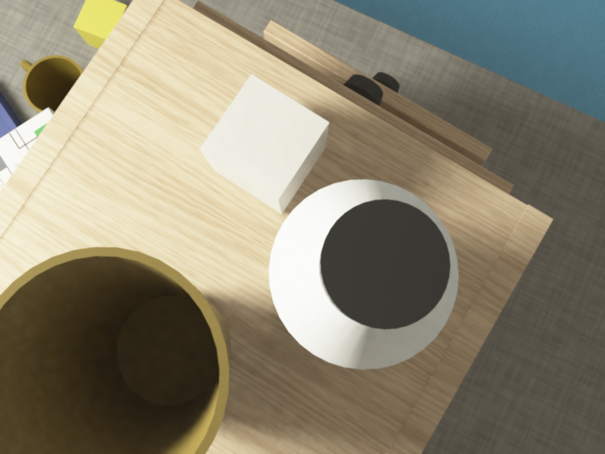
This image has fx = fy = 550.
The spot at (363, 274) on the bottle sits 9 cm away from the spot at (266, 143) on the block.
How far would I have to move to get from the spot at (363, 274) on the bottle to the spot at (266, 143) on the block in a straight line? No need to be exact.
Based on your figure, 9 cm.
